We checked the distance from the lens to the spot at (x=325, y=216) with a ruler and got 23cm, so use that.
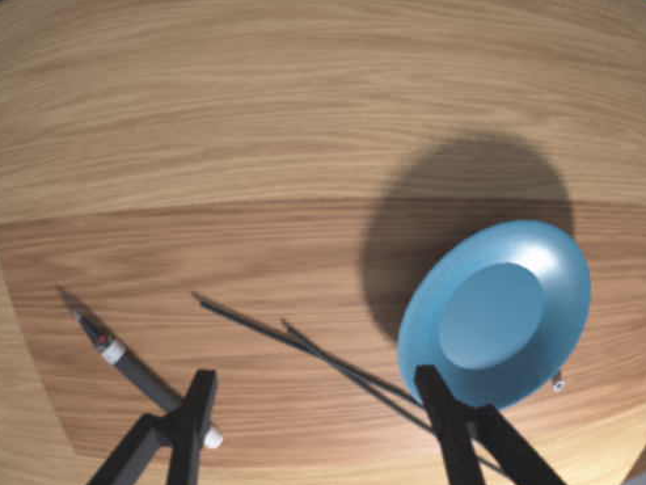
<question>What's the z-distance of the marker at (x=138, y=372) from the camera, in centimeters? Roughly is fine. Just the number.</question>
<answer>24</answer>
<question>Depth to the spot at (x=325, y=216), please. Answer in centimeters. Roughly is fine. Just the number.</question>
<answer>23</answer>
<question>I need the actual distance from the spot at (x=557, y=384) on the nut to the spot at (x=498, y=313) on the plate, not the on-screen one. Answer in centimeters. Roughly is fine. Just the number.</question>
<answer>11</answer>
